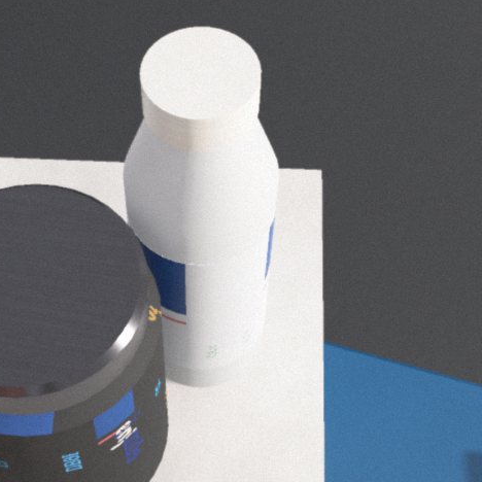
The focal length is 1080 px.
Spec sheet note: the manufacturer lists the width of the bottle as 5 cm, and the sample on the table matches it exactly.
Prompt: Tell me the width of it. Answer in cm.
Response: 5 cm

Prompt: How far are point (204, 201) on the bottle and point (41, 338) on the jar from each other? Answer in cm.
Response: 6.6 cm

